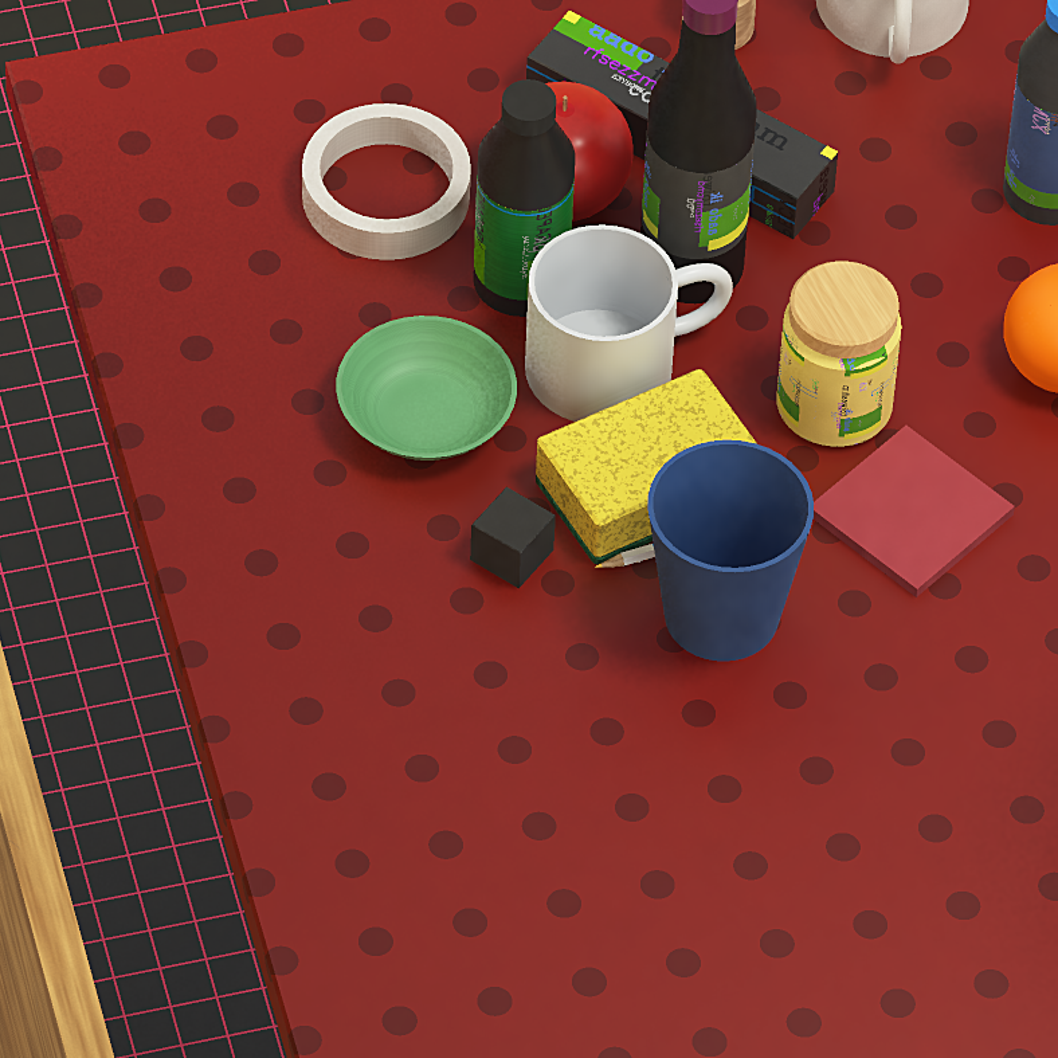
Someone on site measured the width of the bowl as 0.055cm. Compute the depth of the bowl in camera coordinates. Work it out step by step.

0.055cm can't be right, so I'll go by the picture.
Physical span: about 10.0 cm
Edges: (336, 388), (516, 388)
Span in pixels = 516 - 336 = 180 px
Focal length: about 7500 px
Distance = focal length * physical span / span in pixels = 7500 * 10.0 / 180 = 416.7 cm
